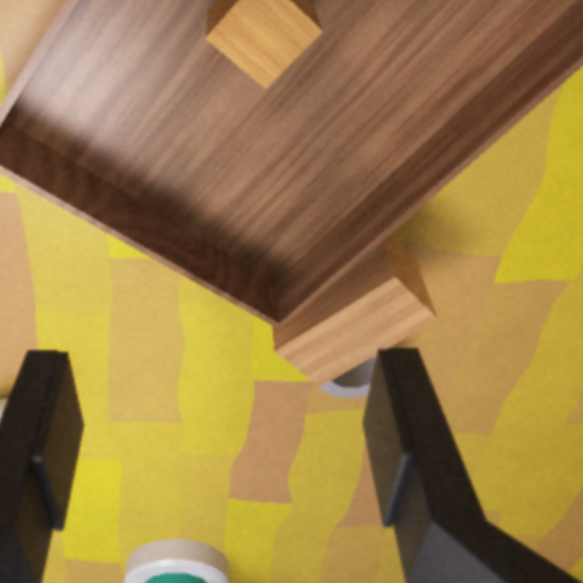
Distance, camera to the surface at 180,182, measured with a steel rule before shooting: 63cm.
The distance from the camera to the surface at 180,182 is 63cm.
